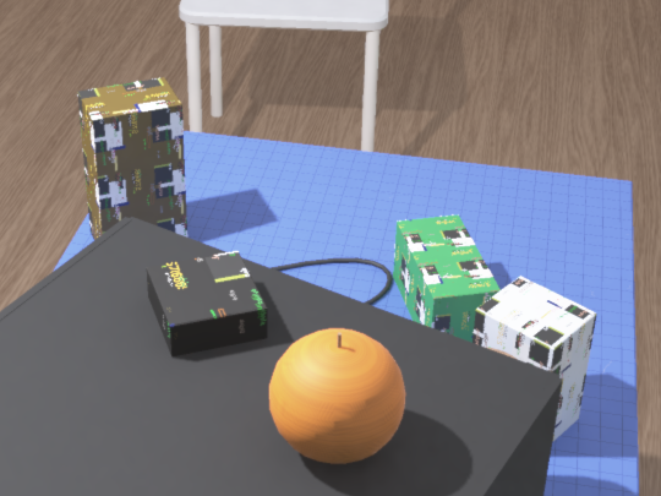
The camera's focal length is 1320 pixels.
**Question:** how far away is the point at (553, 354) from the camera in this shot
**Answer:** 1090 mm

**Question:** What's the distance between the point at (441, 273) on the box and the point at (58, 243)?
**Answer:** 1720 mm

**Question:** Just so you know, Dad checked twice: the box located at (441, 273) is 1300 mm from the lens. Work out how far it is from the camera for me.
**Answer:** 1300 mm

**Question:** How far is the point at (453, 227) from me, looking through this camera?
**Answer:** 1368 mm

